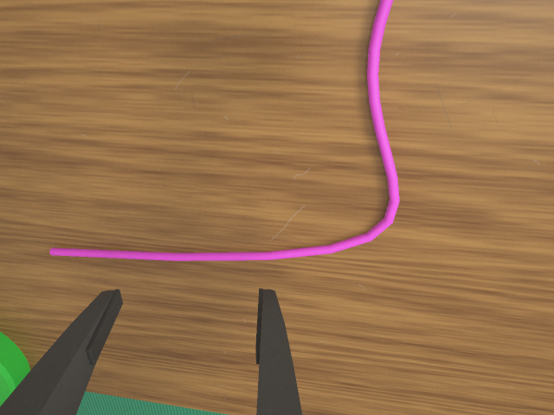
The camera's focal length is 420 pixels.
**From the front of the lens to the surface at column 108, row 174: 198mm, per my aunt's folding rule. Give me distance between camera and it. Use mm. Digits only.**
198

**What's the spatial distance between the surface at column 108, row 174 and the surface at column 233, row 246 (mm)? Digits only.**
68

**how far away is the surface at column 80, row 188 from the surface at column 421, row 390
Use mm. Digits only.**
209

